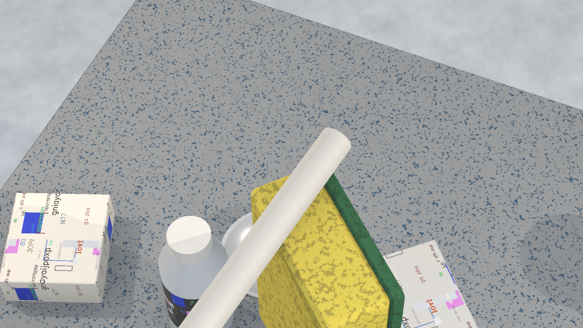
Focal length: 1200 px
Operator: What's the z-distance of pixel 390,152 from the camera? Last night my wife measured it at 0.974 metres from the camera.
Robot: 0.974 metres
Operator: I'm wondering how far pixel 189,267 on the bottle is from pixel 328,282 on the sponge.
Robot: about 0.352 metres
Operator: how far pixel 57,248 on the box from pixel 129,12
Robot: about 0.265 metres
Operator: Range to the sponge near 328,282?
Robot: about 0.463 metres
